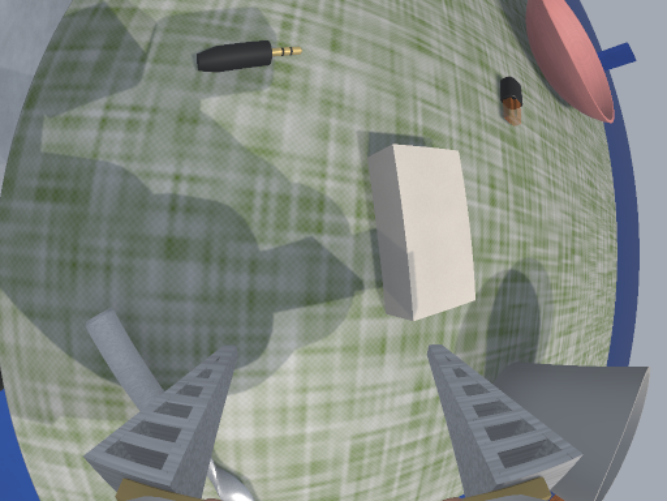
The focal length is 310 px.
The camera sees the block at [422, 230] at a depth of 11 cm.
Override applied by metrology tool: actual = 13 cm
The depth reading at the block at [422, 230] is 13 cm.
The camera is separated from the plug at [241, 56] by 11 cm.
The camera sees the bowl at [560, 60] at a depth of 19 cm.
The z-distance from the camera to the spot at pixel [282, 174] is 13 cm.
